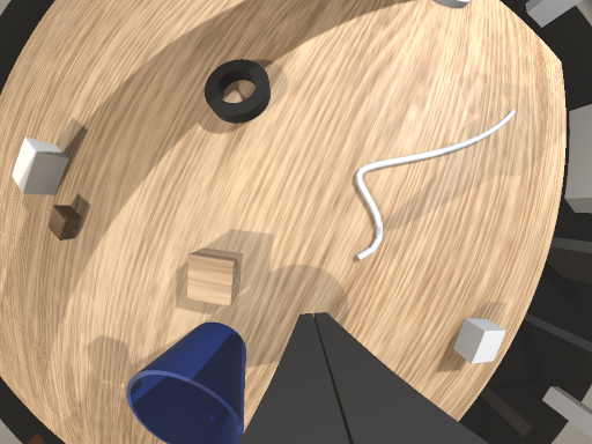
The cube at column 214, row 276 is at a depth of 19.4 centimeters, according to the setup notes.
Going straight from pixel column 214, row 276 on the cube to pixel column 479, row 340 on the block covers 28.4 centimeters.
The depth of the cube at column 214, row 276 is 19.4 centimeters.
